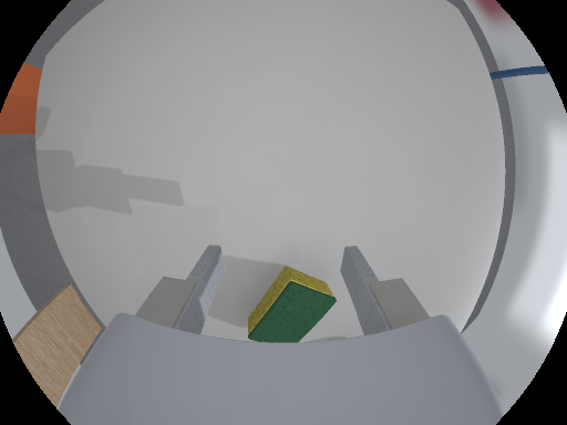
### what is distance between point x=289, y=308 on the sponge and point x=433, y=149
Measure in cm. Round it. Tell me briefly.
Around 26 cm, point to point.

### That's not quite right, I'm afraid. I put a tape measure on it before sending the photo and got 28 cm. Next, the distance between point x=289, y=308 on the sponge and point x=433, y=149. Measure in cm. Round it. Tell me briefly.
28 cm

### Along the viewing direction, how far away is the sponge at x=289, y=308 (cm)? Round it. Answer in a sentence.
That's 17 cm.

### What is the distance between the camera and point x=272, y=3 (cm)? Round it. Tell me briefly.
12 cm from the camera.

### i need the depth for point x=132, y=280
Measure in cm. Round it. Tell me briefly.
18 cm.

